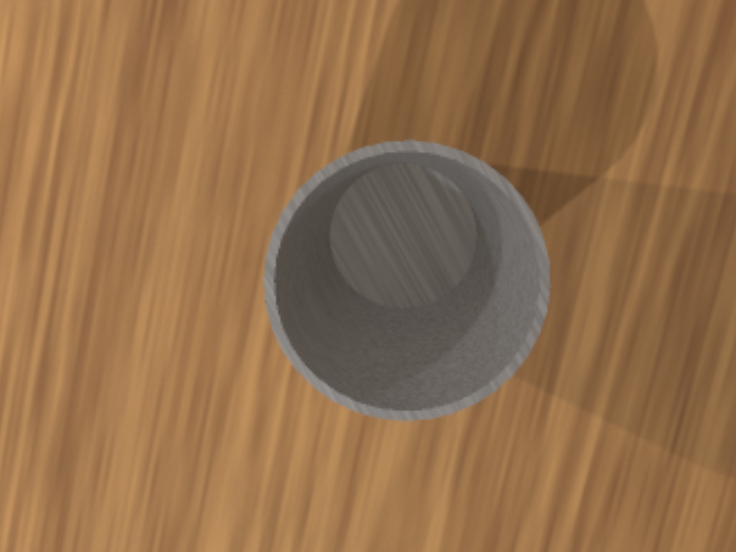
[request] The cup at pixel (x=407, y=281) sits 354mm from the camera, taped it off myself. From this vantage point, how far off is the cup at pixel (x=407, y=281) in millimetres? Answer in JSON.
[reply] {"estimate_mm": 354}
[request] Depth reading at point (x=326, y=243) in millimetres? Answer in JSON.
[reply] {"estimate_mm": 347}
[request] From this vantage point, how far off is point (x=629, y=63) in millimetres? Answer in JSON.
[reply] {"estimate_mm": 344}
